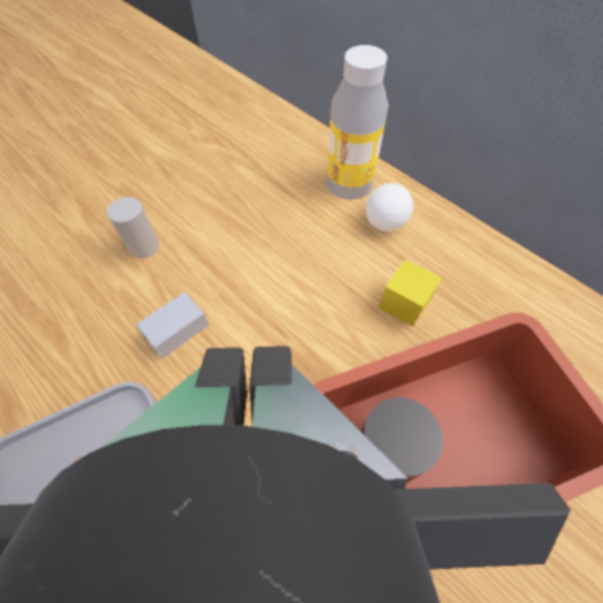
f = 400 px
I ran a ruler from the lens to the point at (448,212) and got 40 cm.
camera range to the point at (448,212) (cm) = 40
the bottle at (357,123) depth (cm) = 33.9
